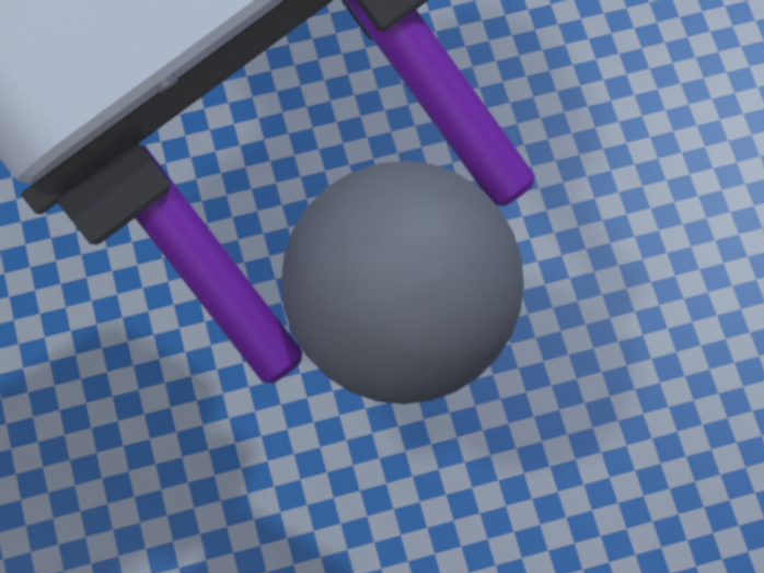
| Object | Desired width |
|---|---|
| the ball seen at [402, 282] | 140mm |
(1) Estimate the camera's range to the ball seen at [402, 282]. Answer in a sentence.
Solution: I'd estimate 319mm.
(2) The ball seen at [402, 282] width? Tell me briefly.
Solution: Approximately 55mm.
